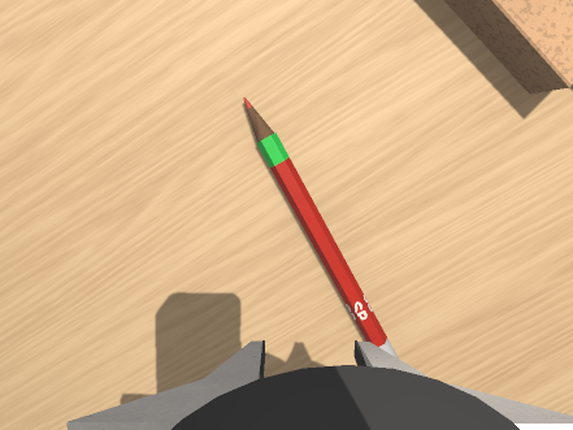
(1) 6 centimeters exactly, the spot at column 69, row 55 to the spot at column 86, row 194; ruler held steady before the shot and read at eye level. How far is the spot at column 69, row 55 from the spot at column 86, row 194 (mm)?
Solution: I'll go with the given 60 mm.
